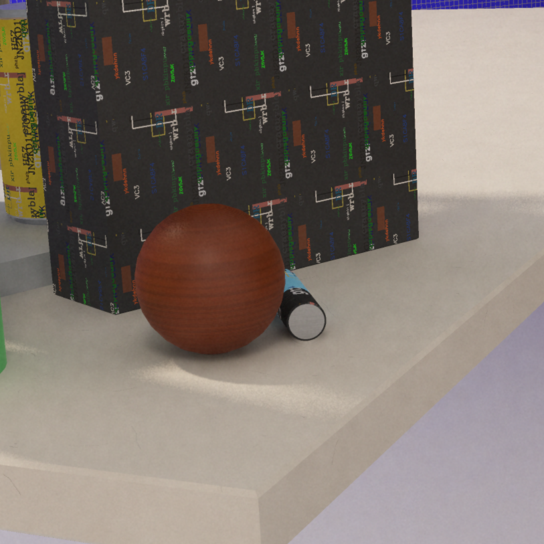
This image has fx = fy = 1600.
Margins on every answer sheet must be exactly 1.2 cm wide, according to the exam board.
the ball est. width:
7 cm
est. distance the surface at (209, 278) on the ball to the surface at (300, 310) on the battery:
6 cm
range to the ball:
67 cm
